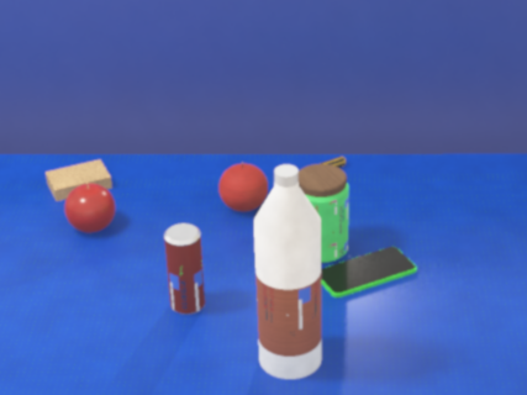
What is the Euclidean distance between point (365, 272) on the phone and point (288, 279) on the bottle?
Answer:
about 31 cm
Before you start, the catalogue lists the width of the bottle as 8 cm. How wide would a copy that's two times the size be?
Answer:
16 cm
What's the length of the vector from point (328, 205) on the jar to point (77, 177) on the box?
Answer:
about 48 cm
